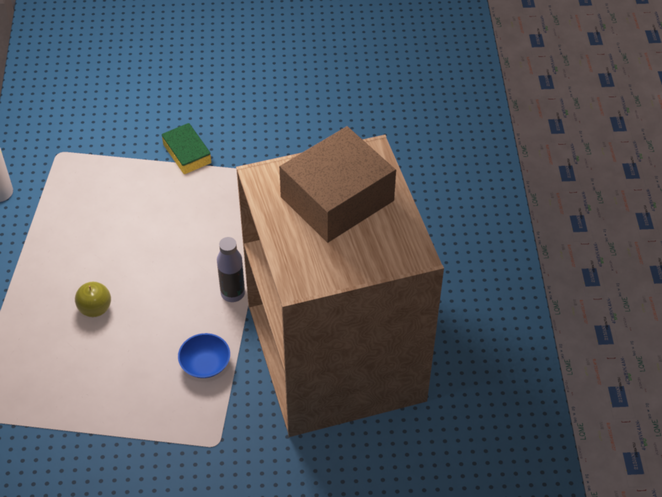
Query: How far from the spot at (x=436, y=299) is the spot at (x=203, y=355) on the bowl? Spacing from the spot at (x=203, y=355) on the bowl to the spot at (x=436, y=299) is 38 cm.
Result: 38 cm
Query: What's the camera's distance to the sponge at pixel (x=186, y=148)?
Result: ~184 cm
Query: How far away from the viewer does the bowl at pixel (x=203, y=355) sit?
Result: ~164 cm
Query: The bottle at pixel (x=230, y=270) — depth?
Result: ~164 cm
